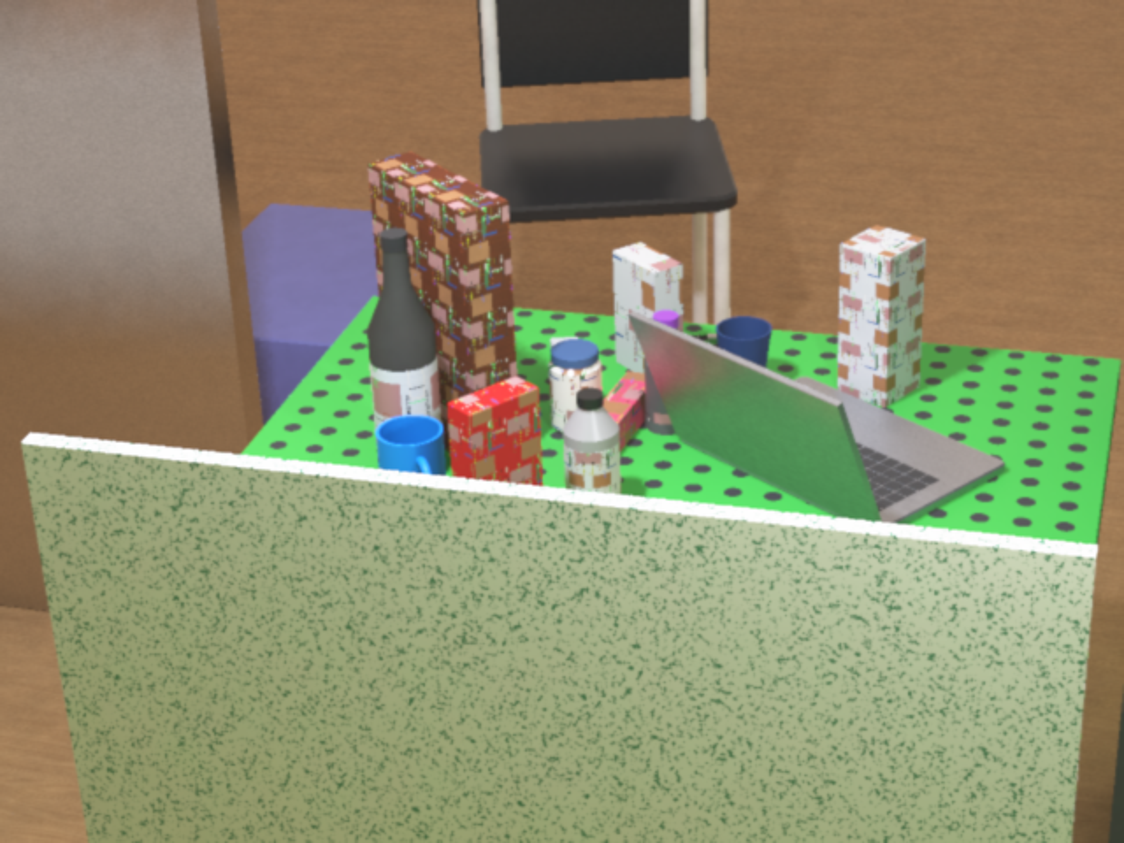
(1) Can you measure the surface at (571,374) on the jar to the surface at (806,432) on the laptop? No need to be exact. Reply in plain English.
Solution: I'd say 0.3 m.
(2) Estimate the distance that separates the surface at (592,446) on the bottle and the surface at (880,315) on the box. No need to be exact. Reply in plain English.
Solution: About 0.4 m apart.
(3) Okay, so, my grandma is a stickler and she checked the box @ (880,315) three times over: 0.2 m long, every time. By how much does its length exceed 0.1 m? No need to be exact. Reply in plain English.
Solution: It works out to 0.1 m.
